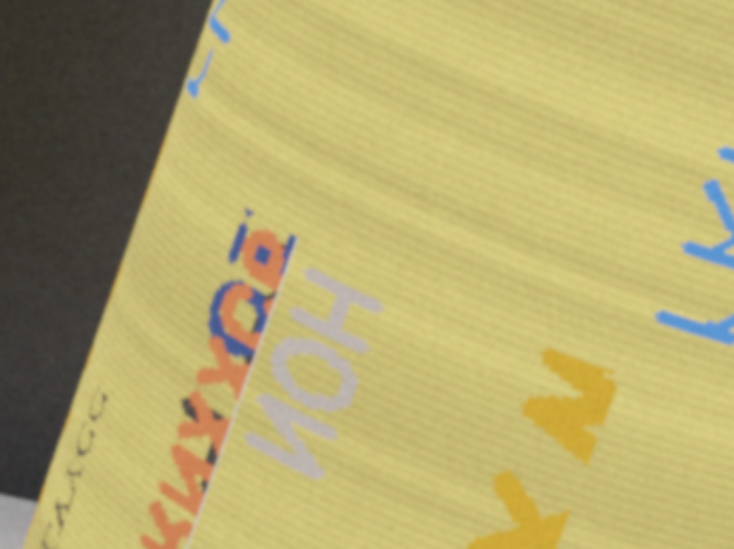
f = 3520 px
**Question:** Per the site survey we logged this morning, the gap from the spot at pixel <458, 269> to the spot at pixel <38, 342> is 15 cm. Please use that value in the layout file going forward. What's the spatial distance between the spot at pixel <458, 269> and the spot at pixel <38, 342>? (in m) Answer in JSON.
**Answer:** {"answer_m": 0.15}

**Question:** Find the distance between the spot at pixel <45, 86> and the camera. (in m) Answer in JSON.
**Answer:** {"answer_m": 0.452}

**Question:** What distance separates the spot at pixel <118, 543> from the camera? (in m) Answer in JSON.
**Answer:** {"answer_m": 0.344}

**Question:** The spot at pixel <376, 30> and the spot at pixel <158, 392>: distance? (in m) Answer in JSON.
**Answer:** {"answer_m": 0.043}

